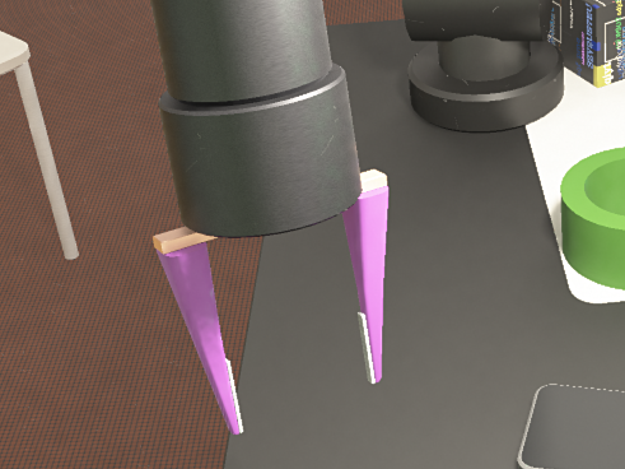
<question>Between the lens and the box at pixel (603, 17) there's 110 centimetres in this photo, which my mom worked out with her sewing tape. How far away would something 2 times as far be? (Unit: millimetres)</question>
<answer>2200 mm</answer>
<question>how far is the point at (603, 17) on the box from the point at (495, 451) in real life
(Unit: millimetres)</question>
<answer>approx. 457 mm</answer>
